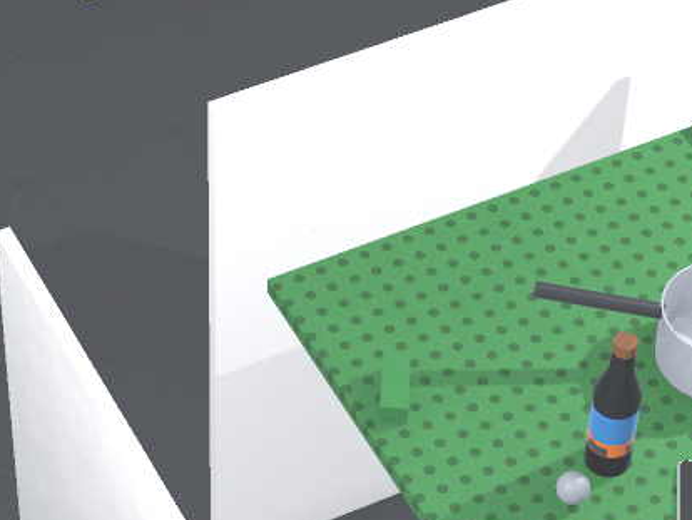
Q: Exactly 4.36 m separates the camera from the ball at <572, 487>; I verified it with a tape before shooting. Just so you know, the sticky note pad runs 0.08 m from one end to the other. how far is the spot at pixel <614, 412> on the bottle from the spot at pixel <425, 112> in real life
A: approx. 0.79 m
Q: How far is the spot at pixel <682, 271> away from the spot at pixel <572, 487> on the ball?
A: approx. 0.44 m
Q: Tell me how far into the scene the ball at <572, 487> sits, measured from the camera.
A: 4.36 m
